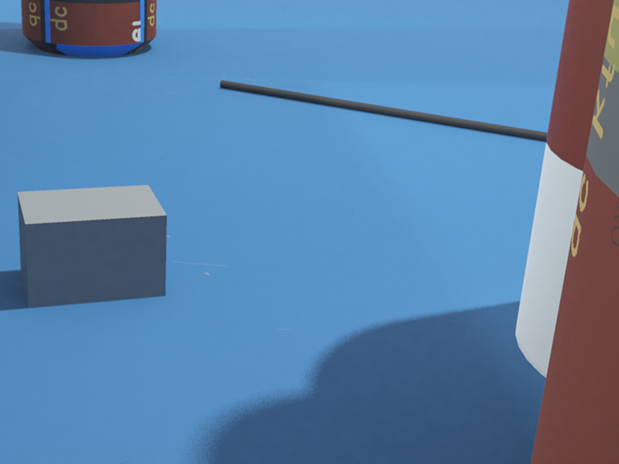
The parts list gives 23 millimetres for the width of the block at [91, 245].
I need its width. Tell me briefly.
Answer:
The block at [91, 245] measures 23 millimetres across.
